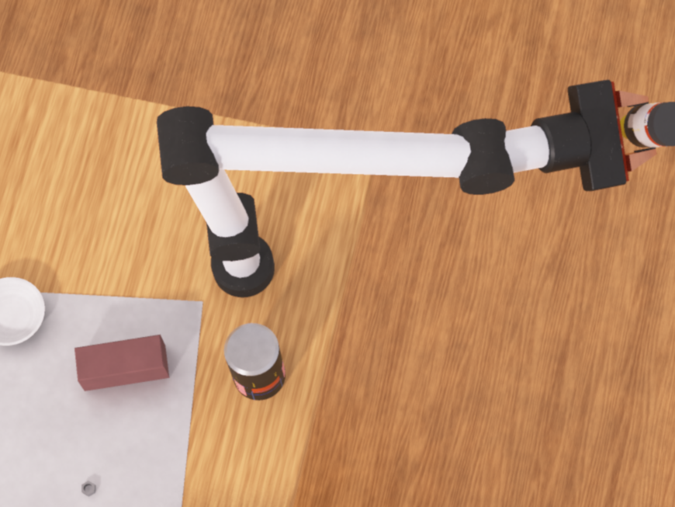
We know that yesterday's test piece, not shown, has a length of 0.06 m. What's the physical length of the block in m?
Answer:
Approx. 0.11 m.
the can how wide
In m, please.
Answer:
Approx. 0.06 m.
